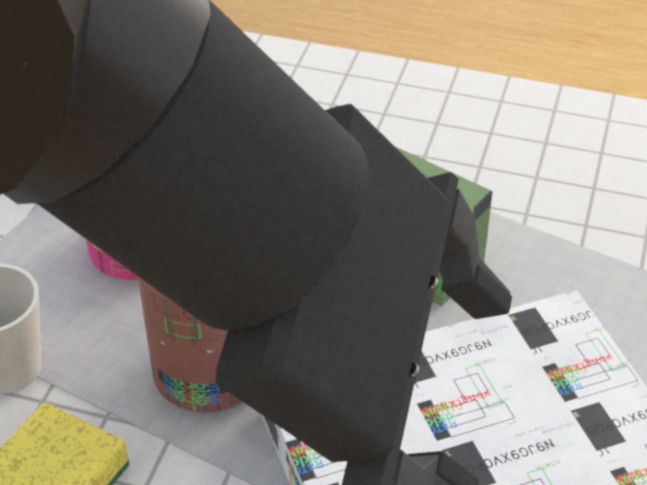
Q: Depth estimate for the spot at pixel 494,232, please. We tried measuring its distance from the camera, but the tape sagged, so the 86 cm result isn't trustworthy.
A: 104.8 cm.
